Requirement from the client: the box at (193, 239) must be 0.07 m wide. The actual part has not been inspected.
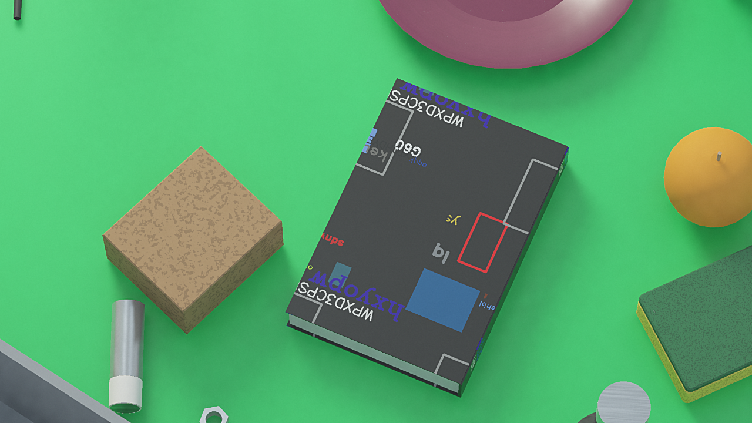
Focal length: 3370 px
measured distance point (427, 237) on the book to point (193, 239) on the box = 0.15 m
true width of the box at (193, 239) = 0.09 m
